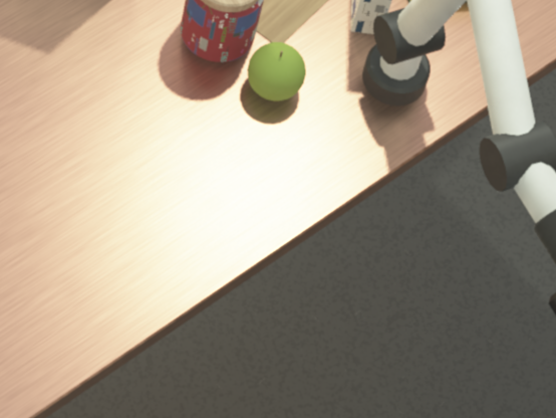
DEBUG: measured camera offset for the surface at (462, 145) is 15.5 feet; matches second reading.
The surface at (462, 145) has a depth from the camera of 15.5 feet.
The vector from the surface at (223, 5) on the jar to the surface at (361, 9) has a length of 0.8 feet.
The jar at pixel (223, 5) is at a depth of 11.9 feet.
